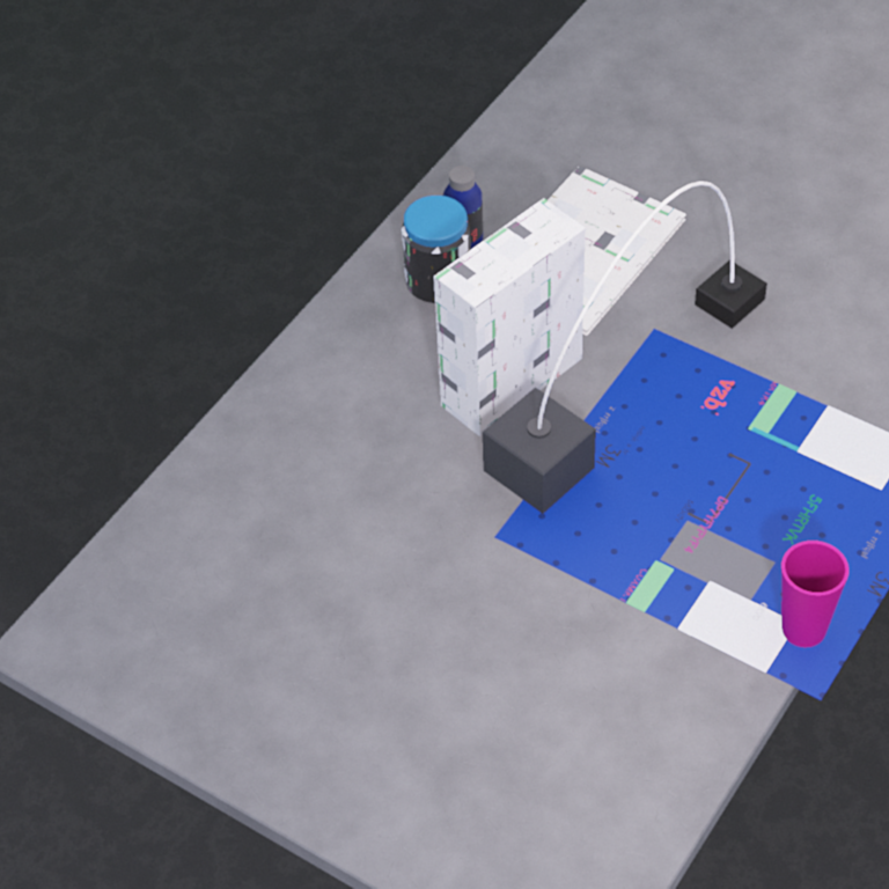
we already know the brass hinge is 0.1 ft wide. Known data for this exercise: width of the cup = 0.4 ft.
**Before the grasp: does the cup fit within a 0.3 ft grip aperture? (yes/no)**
No.

